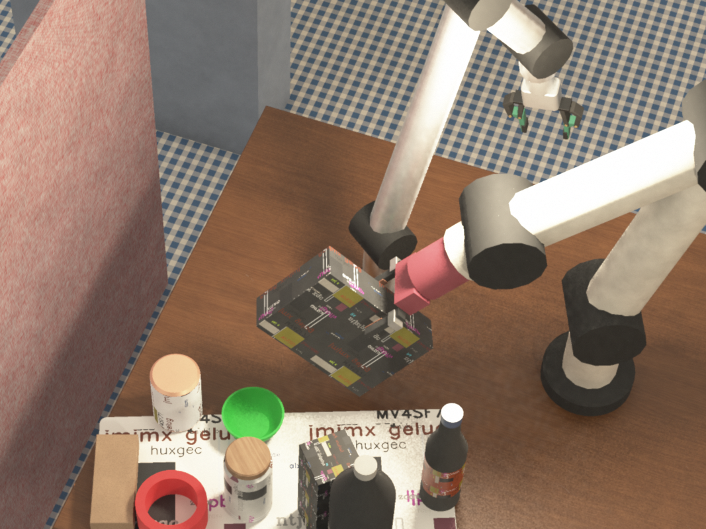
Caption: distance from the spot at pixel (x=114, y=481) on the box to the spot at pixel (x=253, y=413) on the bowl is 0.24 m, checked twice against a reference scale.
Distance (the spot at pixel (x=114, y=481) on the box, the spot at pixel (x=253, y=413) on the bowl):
0.24 m
